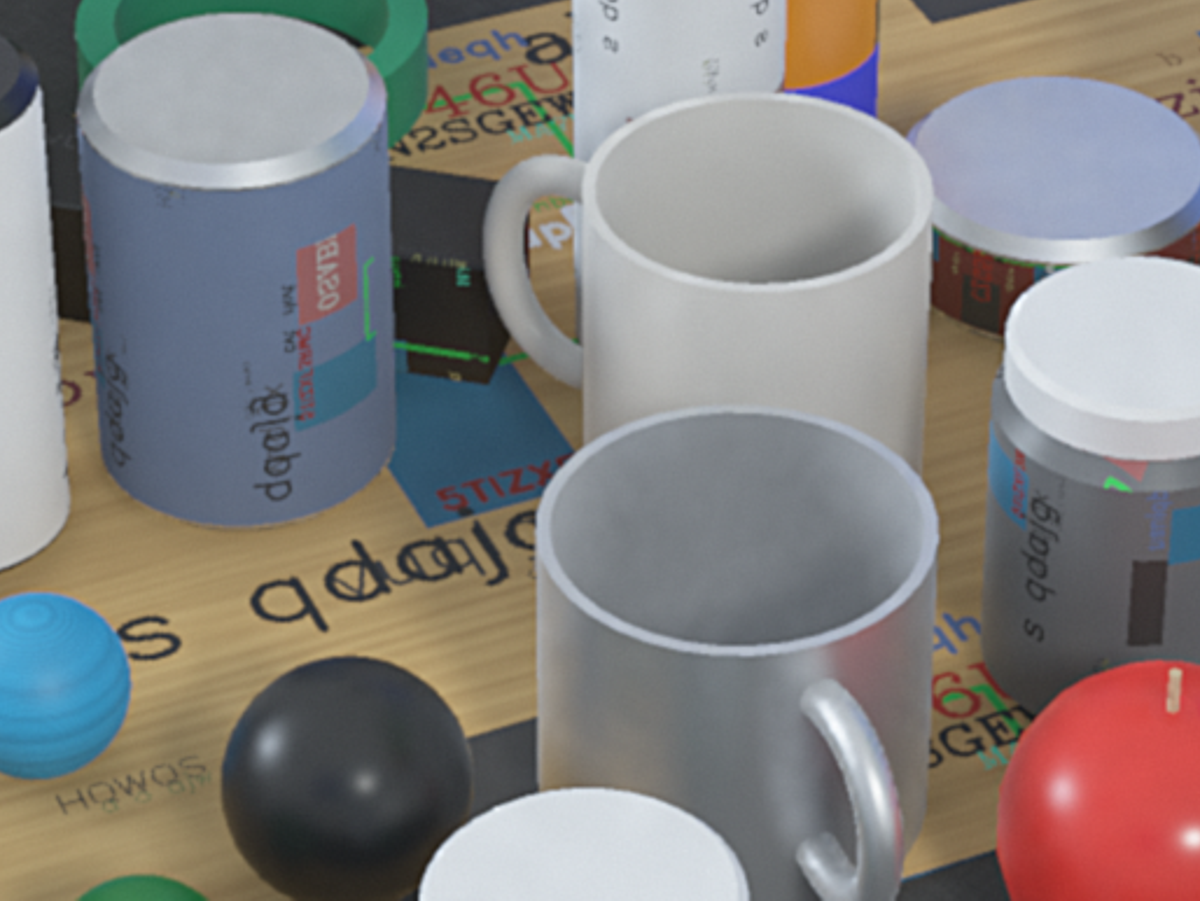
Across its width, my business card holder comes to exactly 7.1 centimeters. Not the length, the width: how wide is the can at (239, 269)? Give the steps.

Distance from the camera ~ 124.9 cm
Endpoints: (89, 277), (390, 268)
Size in the image = sqrt((390 - 89)**2 + (277 - 268)**2) = 301 px
Focal length ~ 5150 px
Physical size = distance from the camera * size in the image / focal length = 124.9 * 301 / 5150 = 7.3 cm
